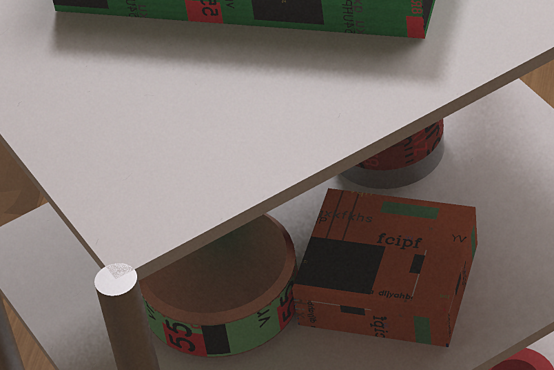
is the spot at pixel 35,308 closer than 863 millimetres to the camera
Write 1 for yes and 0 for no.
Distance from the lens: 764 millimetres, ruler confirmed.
1

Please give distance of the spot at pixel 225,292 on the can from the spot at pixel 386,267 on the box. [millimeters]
62 millimetres

